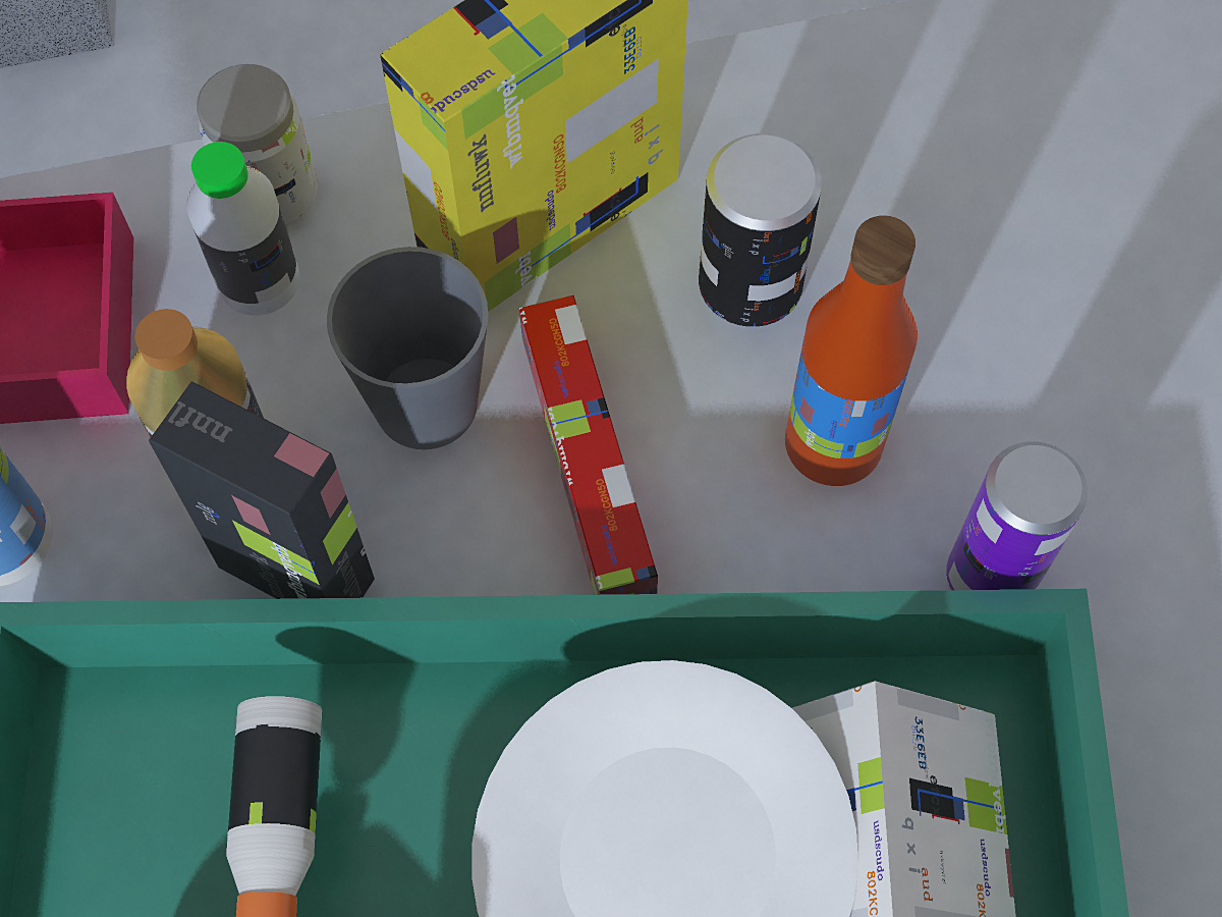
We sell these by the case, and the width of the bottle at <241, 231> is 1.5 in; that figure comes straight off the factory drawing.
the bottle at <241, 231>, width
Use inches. 1.5
